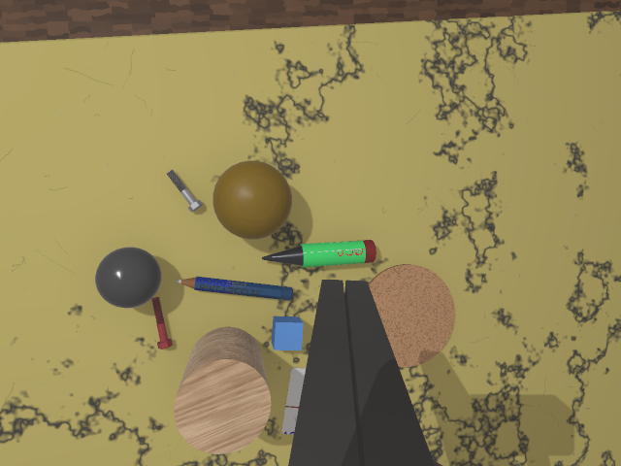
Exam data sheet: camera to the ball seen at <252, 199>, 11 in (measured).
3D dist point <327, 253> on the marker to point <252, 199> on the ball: 3.3 in
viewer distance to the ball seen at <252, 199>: 11 in
